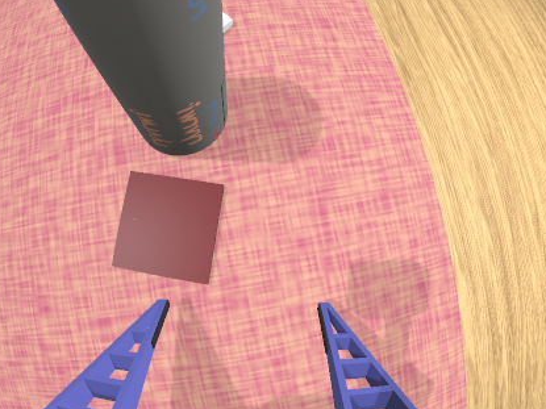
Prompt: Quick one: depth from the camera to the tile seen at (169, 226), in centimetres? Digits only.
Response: 16.7

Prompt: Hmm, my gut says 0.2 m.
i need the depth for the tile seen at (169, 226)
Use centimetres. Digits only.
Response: 16.7

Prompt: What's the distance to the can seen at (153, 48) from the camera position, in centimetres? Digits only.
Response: 8.4

